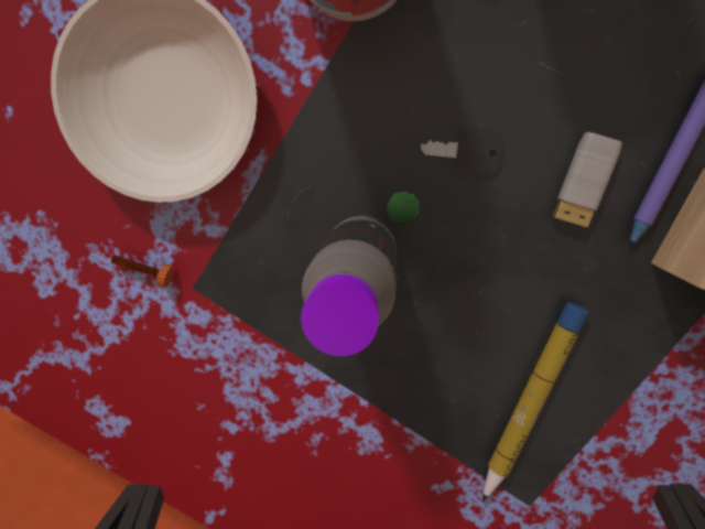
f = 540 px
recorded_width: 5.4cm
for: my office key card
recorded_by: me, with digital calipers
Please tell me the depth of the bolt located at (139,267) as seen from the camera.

33.9cm

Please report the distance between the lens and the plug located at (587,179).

30.3cm

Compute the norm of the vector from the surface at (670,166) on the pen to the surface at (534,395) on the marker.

15.2cm

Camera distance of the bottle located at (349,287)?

20.7cm

